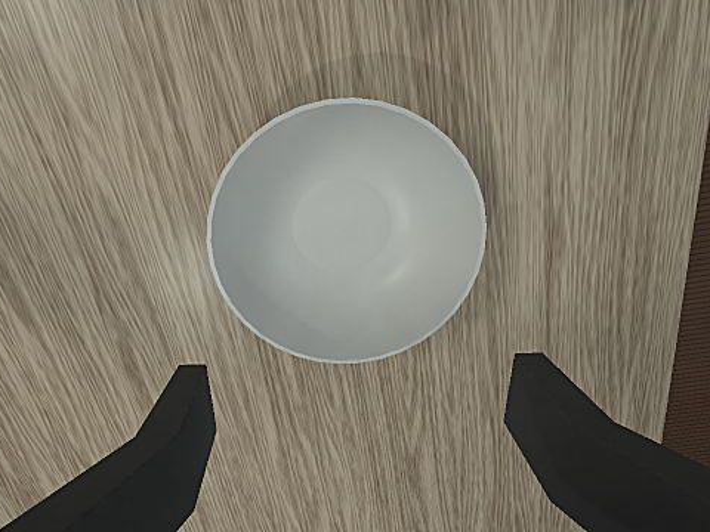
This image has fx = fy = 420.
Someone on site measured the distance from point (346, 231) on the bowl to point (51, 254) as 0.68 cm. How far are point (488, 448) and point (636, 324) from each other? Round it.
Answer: I get 17 cm.
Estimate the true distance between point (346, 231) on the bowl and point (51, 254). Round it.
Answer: It looks closer to 24 cm, so I'd double-check that 0.68 cm.
